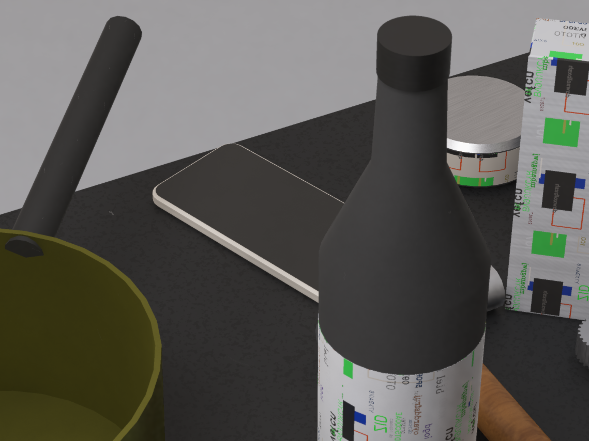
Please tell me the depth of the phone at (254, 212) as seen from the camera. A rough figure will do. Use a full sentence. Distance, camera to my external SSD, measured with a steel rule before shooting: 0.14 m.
The phone at (254, 212) is at a depth of 1.08 m.
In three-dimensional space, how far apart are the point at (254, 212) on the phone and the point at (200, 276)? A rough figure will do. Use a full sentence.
Measured in 3D, the distance from the point at (254, 212) on the phone to the point at (200, 276) is 0.06 m.
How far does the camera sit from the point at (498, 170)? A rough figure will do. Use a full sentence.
Measured from the camera, the point at (498, 170) is 1.1 m away.
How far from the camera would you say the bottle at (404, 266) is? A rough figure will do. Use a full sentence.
The camera sees the bottle at (404, 266) at a depth of 0.73 m.
